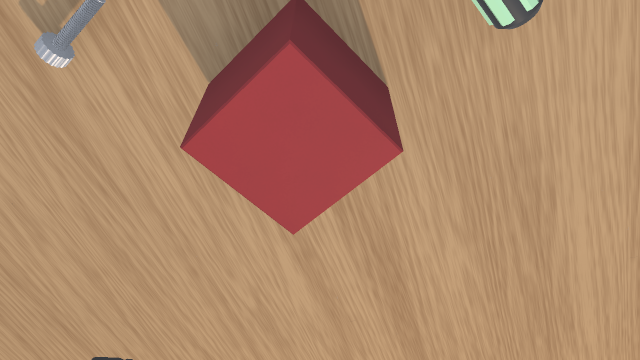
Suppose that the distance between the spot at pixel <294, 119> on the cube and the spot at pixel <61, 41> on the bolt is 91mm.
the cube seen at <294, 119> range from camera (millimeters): 148
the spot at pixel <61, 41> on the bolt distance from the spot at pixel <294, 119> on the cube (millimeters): 91
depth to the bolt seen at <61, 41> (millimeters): 176
